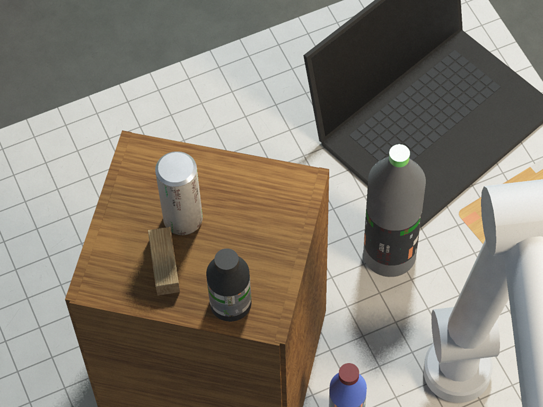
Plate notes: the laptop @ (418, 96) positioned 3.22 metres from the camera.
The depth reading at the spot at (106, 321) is 2.44 metres.
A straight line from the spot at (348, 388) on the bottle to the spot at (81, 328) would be 0.51 metres long.
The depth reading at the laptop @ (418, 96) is 3.22 metres.
